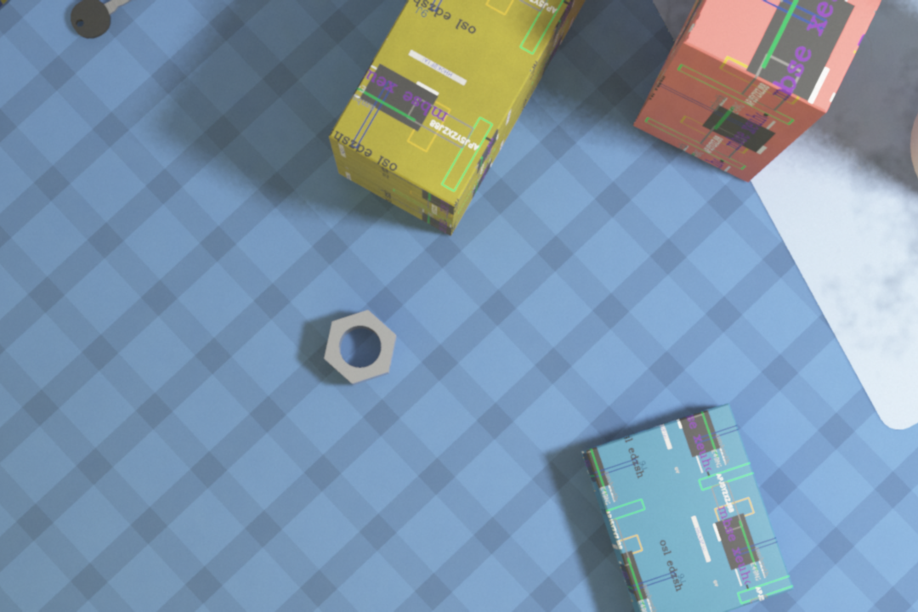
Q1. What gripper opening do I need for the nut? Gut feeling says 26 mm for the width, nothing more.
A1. 32 mm

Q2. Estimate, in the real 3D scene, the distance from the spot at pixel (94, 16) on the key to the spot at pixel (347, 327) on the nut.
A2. 206 mm

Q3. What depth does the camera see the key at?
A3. 872 mm

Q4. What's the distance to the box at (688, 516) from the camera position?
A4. 823 mm

